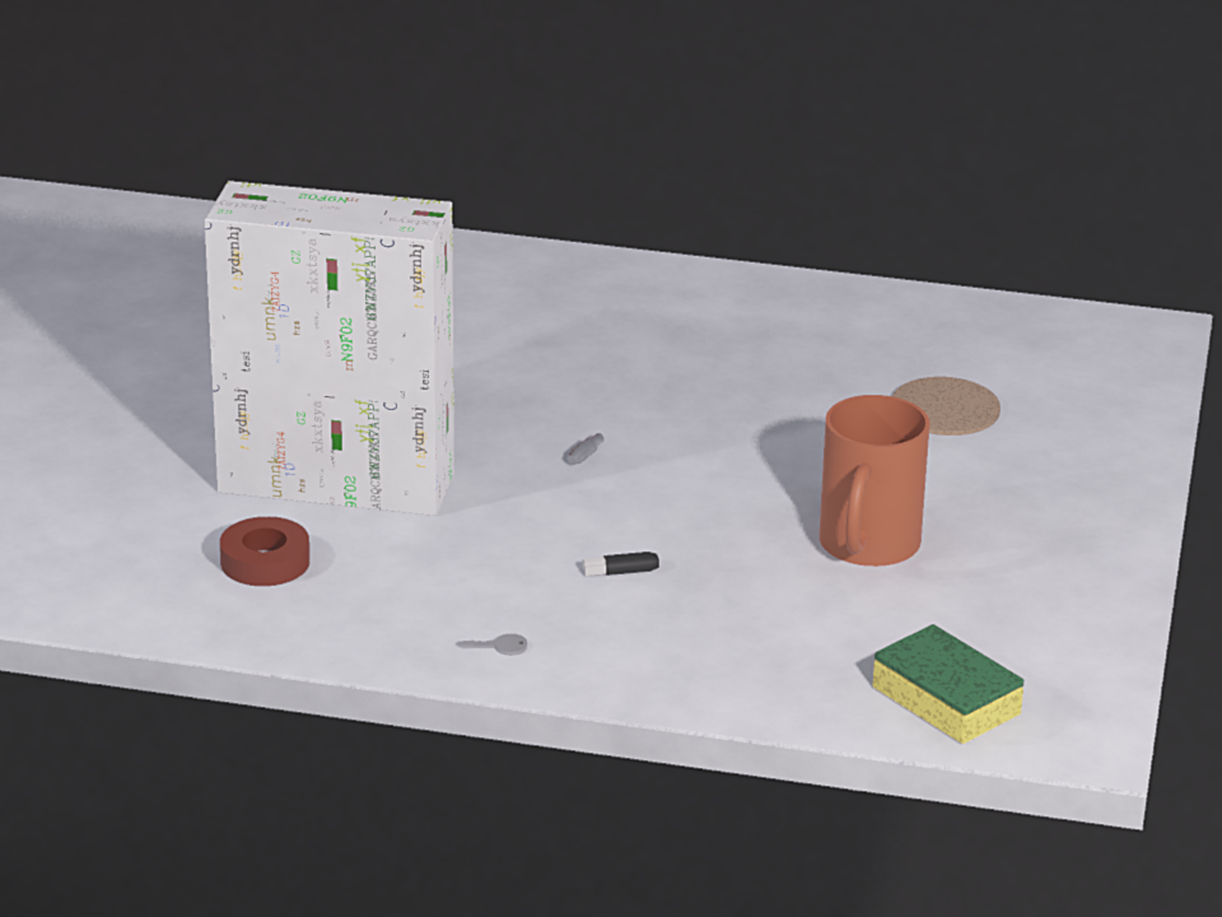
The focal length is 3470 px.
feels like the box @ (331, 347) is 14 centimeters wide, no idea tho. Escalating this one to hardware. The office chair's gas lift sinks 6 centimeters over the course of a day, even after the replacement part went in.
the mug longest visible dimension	12 centimeters
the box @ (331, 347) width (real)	17 centimeters
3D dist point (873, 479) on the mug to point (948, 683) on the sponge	20 centimeters
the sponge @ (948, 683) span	10 centimeters
